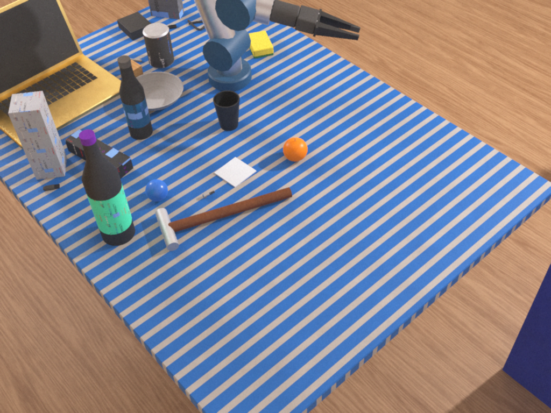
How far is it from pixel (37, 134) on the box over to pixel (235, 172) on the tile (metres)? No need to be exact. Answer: 0.5 m
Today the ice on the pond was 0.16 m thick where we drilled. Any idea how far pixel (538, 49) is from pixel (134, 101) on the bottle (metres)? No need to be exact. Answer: 2.2 m
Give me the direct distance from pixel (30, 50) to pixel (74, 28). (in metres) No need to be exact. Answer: 1.6 m
